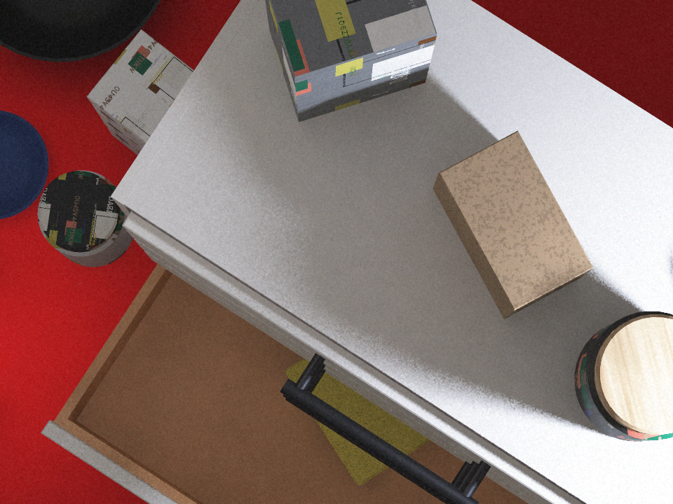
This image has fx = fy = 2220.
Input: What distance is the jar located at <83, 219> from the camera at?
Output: 1.81 m.
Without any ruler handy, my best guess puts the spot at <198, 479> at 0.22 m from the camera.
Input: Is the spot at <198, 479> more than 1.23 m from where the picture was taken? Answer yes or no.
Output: Yes.
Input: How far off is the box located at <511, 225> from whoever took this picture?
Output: 1.39 m.
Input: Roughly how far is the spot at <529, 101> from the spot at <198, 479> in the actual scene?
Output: 0.5 m.
